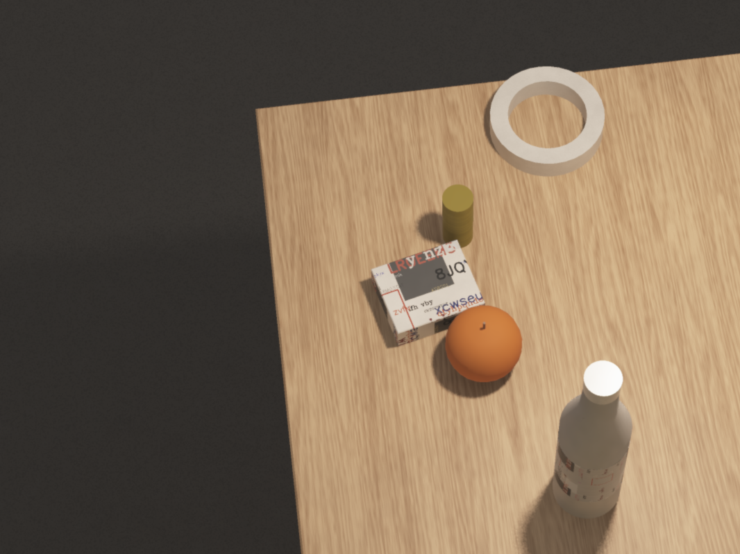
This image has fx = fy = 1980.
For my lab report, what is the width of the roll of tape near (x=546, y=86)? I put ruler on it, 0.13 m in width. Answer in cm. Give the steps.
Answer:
True span = 13.0 cm (from the question)
There's nothing to calculate: the width is 13.0 cm.
